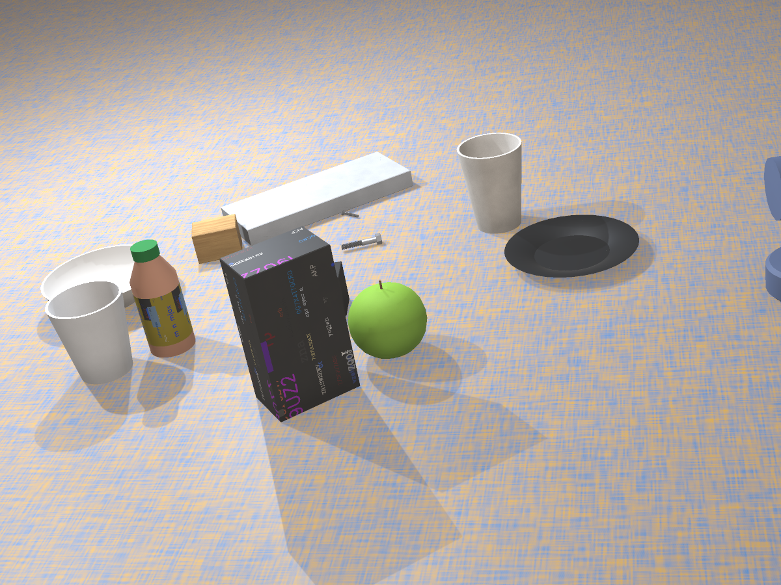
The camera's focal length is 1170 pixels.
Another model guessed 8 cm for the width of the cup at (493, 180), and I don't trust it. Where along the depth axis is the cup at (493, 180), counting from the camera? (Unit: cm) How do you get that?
Real size: about 6.7 cm
Endpoints: (466, 183), (520, 183)
Size in the image = 520 - 466 = 54 px
Depth = focal length * real size / size in the image = 1170 * 6.7 / 54 = 145.2 cm
